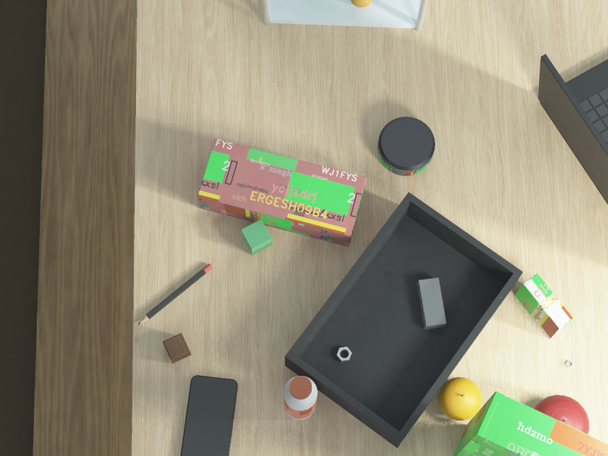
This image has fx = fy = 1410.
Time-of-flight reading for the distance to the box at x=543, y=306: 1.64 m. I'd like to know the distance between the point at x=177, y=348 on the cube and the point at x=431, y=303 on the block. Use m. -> ~0.31 m
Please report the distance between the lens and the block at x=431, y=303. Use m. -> ~1.68 m
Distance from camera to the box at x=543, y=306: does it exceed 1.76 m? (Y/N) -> N
